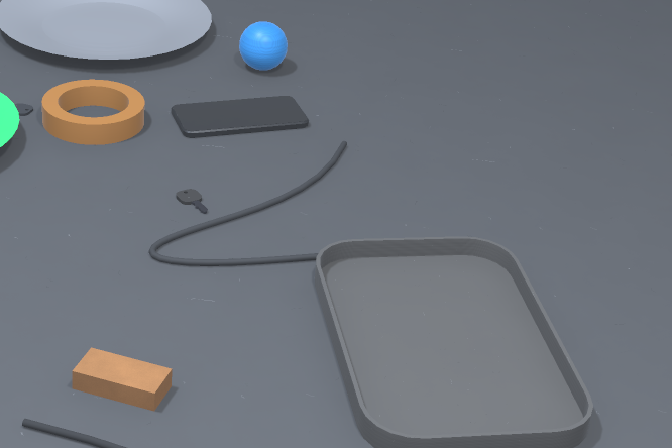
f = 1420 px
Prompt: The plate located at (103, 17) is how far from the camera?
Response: 175.9 centimetres

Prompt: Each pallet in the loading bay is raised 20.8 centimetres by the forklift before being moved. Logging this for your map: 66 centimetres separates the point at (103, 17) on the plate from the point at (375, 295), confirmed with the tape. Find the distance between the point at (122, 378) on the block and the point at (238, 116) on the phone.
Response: 49.3 centimetres

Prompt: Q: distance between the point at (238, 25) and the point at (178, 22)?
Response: 7.8 centimetres

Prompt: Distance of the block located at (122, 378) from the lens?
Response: 110.9 centimetres

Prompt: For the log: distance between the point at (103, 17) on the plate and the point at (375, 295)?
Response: 66 centimetres

